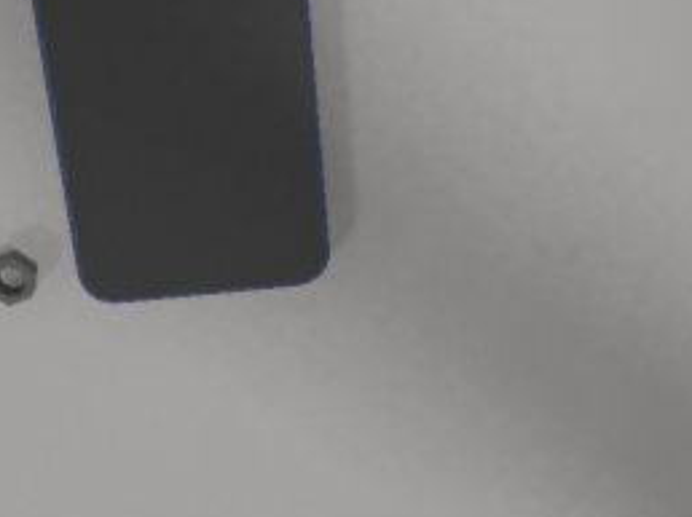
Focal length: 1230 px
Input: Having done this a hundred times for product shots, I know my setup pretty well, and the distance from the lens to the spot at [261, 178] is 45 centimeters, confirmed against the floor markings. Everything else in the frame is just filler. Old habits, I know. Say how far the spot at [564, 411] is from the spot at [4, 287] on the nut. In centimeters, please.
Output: about 22.9 centimeters
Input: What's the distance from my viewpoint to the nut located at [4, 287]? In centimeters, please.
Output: about 46.6 centimeters
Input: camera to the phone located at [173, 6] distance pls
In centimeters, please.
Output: about 42.4 centimeters
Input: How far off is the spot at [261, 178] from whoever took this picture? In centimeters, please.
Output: 45 centimeters
